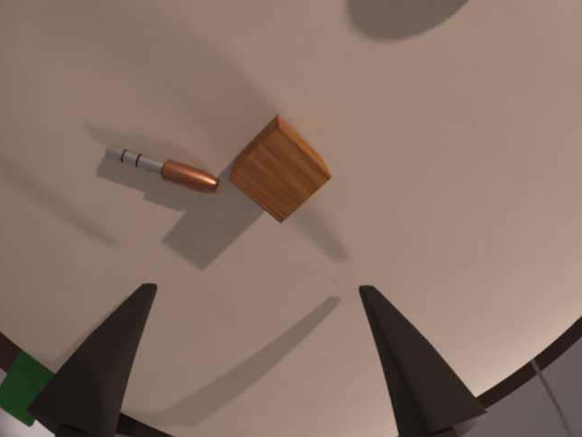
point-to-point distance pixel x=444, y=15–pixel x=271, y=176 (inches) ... 4.2
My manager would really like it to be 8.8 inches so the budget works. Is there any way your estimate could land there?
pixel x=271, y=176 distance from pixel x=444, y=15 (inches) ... 4.2
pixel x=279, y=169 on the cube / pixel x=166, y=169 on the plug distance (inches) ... 2
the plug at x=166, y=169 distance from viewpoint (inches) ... 4.5
